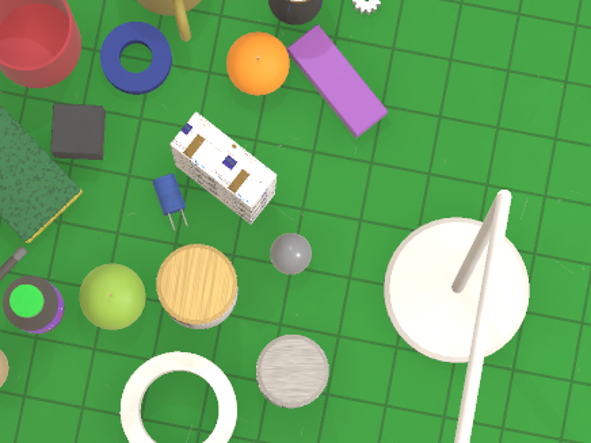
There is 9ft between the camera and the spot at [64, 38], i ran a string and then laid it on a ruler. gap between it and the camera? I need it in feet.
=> 9ft
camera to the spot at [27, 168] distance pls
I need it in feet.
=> approx. 9ft
